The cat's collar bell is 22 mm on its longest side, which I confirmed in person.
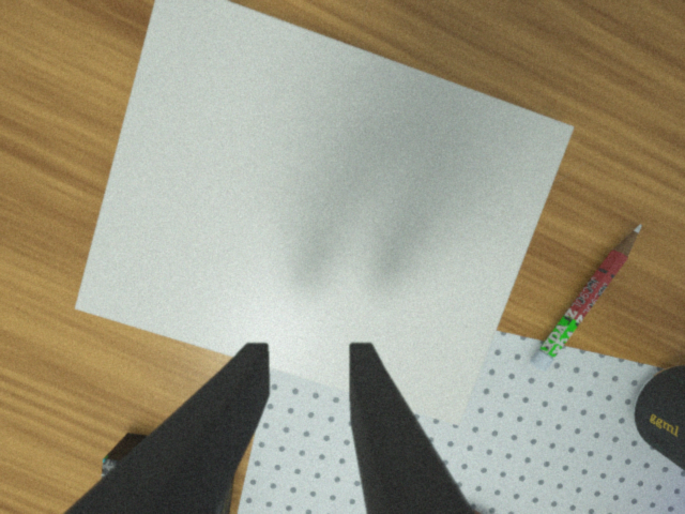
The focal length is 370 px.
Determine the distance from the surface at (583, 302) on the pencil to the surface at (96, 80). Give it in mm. 281 mm
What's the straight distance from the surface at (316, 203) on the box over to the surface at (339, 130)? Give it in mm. 36 mm
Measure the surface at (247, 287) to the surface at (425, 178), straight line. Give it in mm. 101 mm
